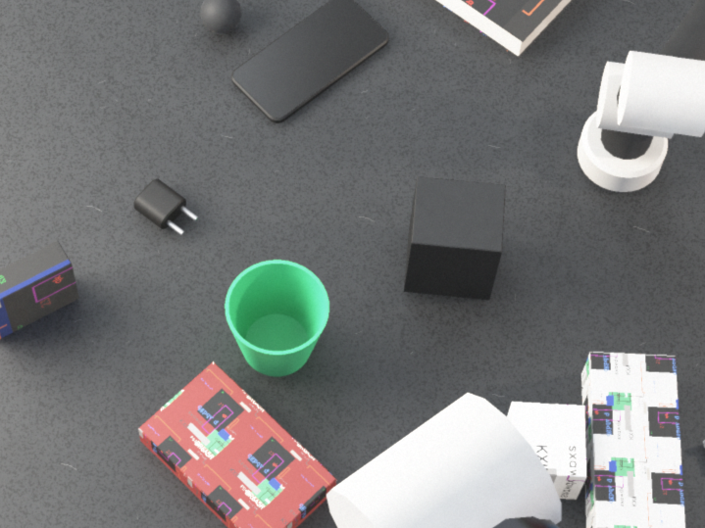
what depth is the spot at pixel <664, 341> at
~63.1 in.

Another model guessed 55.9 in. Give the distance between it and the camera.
~63.1 in.

